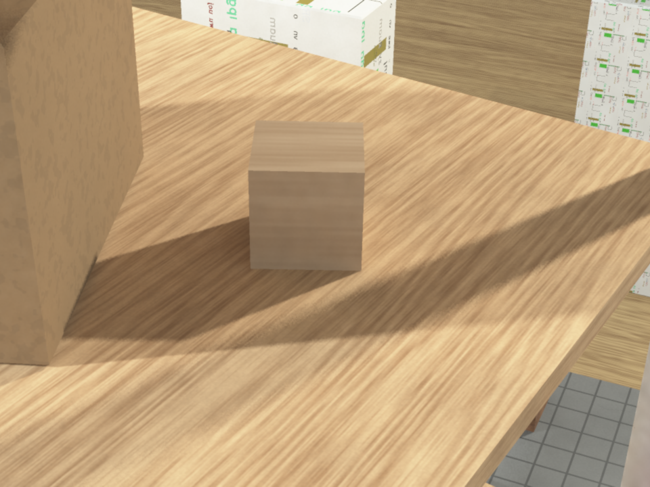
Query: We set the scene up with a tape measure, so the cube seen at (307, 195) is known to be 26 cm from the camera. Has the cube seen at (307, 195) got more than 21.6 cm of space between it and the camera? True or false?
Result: true
